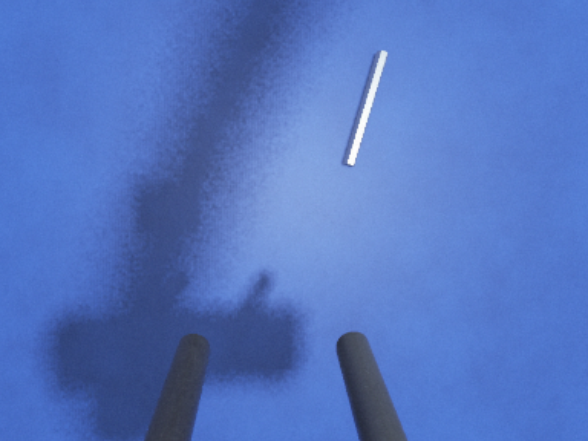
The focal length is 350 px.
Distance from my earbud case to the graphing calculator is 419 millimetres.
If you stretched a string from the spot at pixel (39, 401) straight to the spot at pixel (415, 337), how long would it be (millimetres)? 256
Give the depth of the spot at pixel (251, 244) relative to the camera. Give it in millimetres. 224
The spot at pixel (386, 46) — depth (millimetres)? 227
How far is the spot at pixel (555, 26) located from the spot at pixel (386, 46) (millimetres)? 112
